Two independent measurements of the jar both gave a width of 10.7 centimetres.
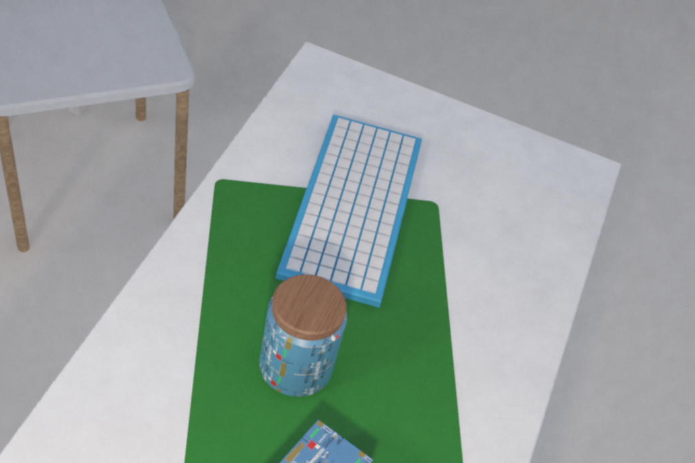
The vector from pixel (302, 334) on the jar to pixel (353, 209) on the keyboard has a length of 41.1 centimetres.
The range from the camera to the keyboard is 159.1 centimetres.
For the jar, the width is 10.7 centimetres.
